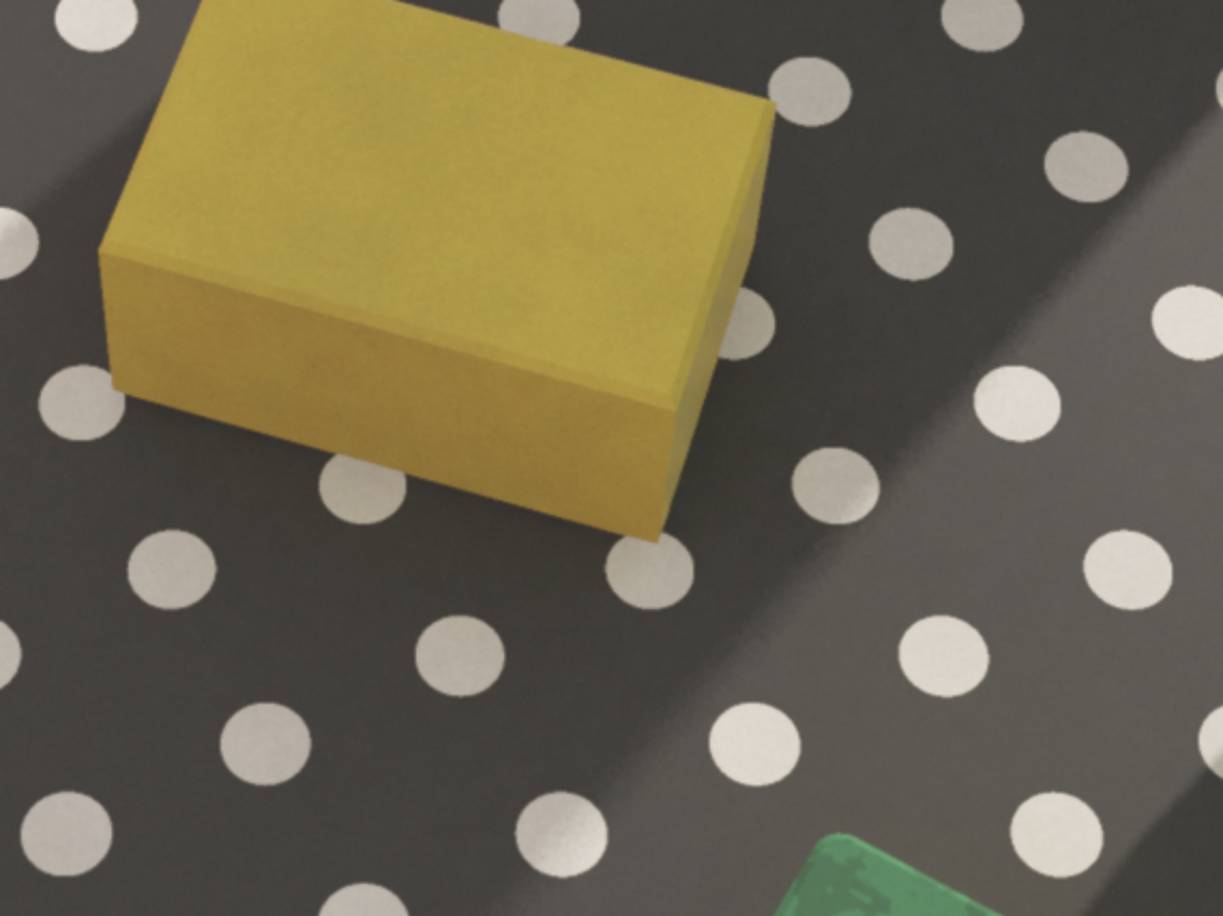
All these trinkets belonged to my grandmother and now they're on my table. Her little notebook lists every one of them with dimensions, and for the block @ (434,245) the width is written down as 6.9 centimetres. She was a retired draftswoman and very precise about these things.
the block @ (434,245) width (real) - 6.9 centimetres
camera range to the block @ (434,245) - 46 centimetres
